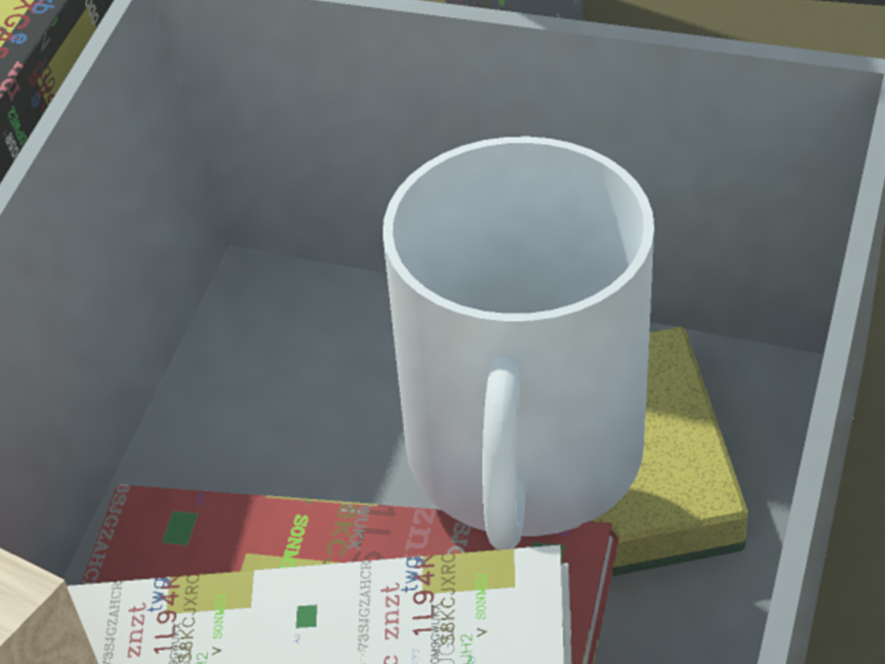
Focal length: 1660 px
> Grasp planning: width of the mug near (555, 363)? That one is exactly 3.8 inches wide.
3.8 inches
